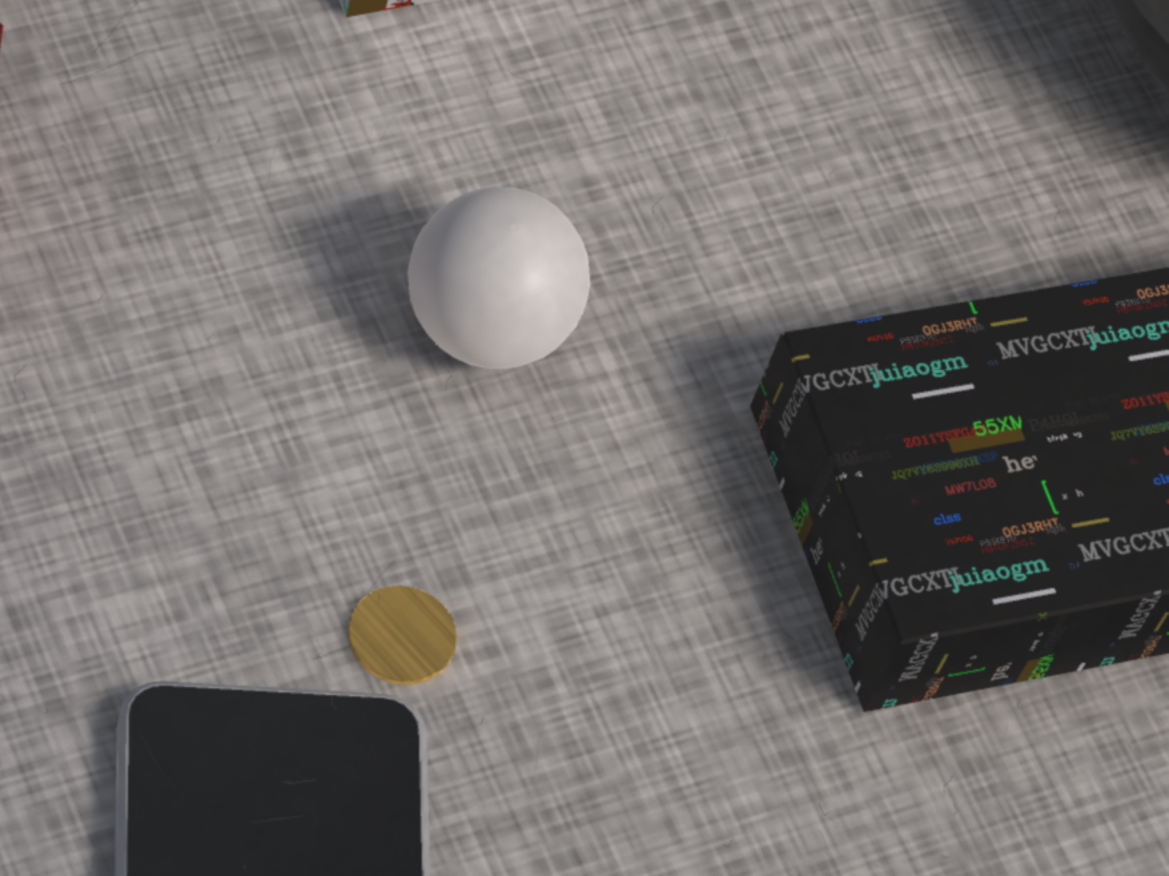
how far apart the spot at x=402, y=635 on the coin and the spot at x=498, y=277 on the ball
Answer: My estimate is 3.4 in.
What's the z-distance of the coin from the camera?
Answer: Its depth is about 40.3 in.
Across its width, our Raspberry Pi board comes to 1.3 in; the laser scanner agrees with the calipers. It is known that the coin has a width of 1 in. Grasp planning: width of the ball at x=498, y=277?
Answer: 1.7 in wide.
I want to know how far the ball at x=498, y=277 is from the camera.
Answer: It's 41.8 in away.
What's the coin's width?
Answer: According to the information above, 1 in.
